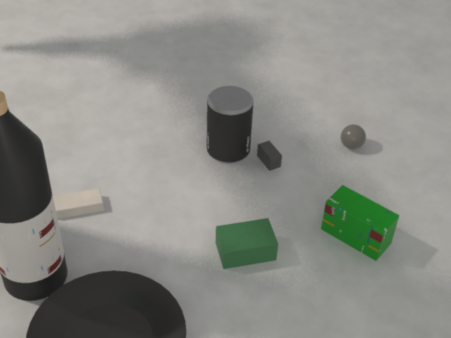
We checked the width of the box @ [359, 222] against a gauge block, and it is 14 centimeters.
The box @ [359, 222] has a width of 14 centimeters.
